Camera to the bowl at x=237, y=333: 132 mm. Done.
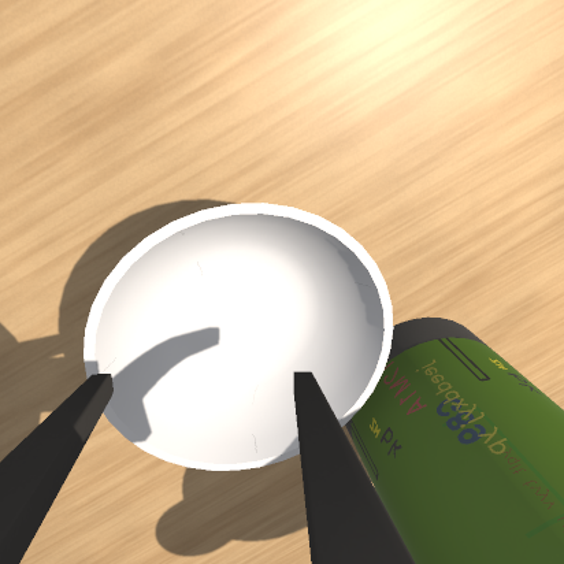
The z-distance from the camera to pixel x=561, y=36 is 117 mm.
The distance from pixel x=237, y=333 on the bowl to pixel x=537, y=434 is 80 mm.
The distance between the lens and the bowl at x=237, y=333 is 132 mm.
